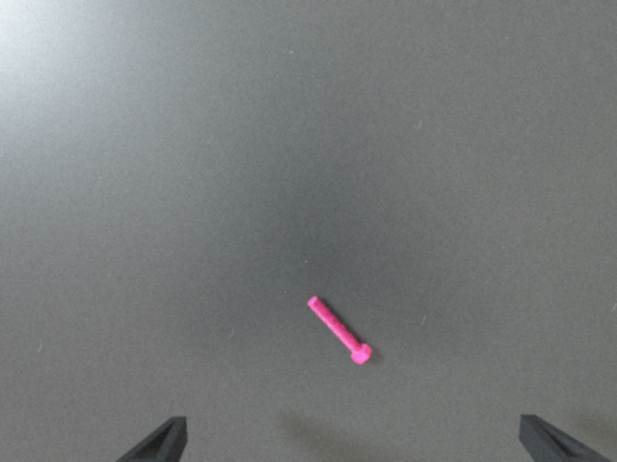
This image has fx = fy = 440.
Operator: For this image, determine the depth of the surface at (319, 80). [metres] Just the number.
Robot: 0.109
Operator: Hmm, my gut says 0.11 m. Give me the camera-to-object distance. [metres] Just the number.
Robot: 0.109
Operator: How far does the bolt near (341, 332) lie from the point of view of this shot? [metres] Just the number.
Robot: 0.118
